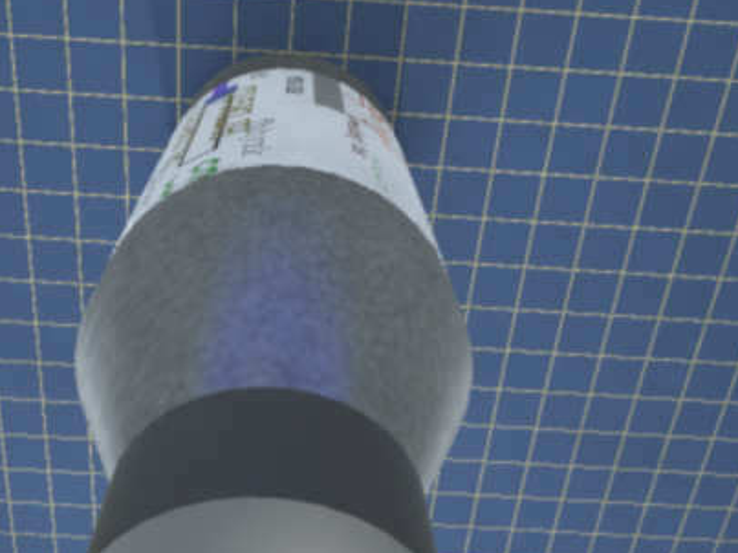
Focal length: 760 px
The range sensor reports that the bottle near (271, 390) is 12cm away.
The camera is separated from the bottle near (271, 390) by 12cm.
